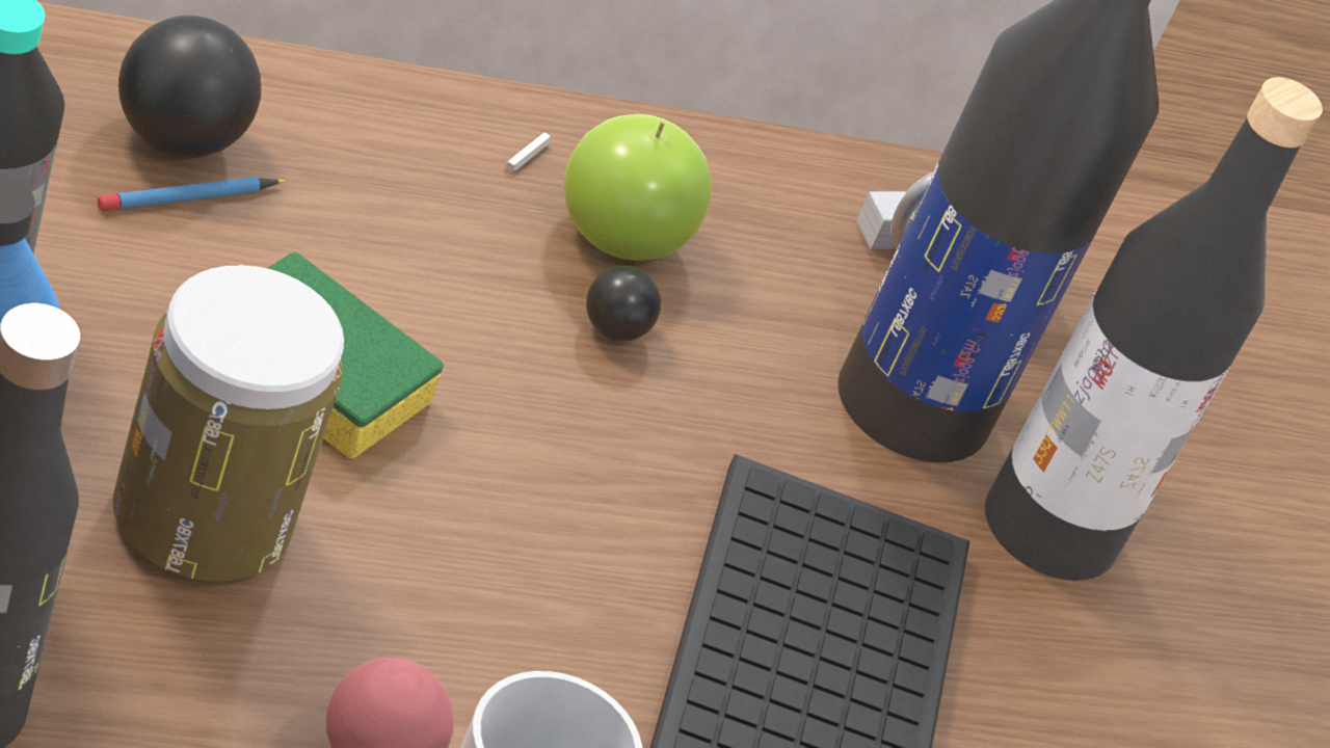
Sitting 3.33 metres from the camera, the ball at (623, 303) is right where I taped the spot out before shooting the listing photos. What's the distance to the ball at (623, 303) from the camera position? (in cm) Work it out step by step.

Distance ≈ 333.0 cm, as given
So the depth is 333.0 cm.
